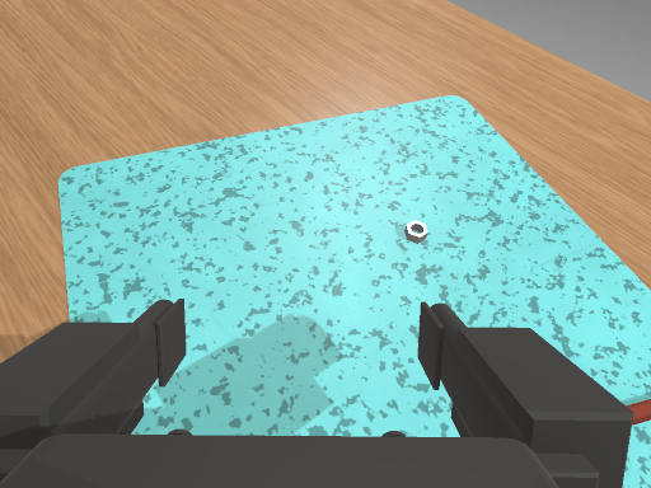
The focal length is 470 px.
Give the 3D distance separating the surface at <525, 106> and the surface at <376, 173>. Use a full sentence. A straight line from the surface at <525, 106> to the surface at <376, 173> would be 5 in long.
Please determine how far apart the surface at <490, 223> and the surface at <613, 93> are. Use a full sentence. A straight line from the surface at <490, 223> to the surface at <613, 93> would be 6.8 in long.
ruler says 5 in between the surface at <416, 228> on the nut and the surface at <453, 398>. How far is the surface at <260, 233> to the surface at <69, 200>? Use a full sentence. The vector from the surface at <260, 233> to the surface at <69, 200> has a length of 4 in.
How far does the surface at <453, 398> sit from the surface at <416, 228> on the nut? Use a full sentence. Going straight from the surface at <416, 228> on the nut to the surface at <453, 398> covers 5 in.
